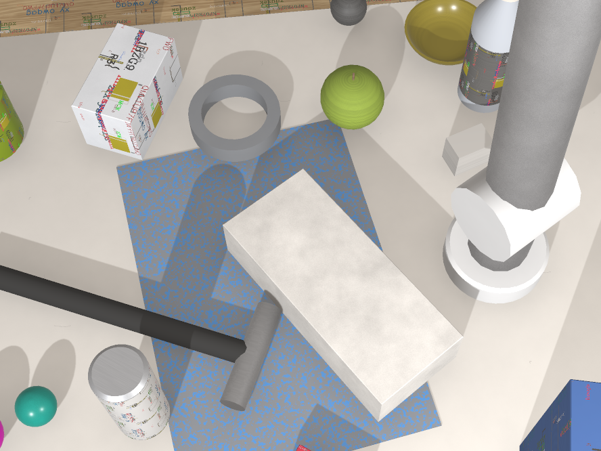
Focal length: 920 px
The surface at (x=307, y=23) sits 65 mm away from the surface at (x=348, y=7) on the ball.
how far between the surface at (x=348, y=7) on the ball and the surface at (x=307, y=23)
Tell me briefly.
65 mm

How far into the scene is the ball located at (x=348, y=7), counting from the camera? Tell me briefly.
Depth: 1120 mm.

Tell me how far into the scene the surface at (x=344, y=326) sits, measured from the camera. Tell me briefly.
Depth: 903 mm.

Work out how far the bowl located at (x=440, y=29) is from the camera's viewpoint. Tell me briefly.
1148 mm from the camera.

